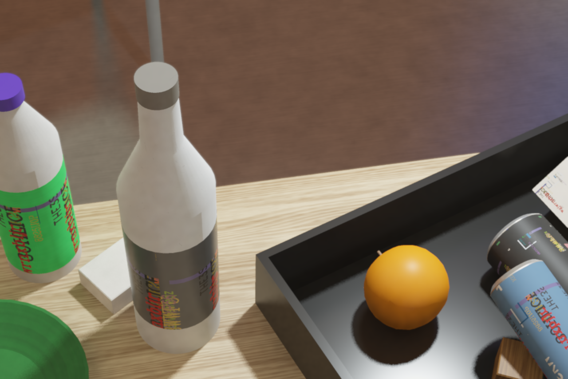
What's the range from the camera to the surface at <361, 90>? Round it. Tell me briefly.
Somewhere near 236 cm.

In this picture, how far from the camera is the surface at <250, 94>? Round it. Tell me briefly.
234 cm, roughly.

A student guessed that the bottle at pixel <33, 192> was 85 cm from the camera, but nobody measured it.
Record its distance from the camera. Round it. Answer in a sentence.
It's 86 cm away.

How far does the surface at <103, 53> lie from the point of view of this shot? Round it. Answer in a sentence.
That's 241 cm.

